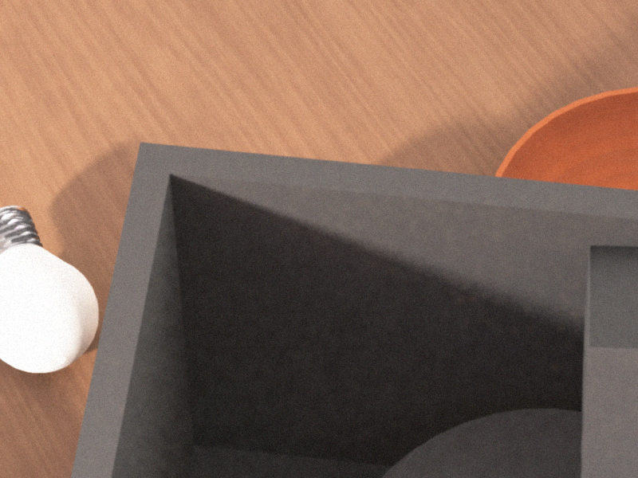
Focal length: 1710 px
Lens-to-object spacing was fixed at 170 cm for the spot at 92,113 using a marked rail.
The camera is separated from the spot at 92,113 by 170 cm.
